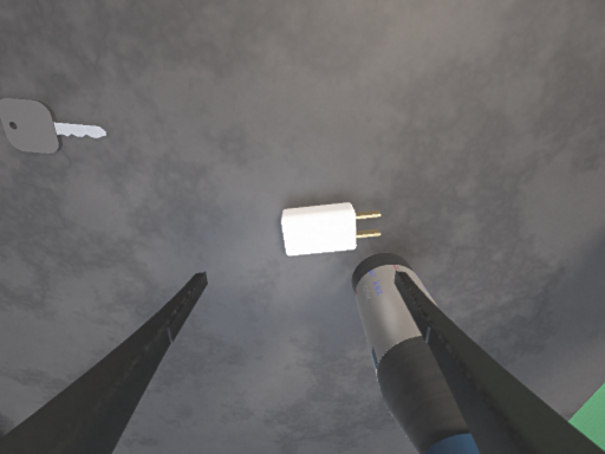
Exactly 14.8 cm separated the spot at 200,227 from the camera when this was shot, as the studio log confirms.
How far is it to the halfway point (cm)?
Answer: 7.4 cm
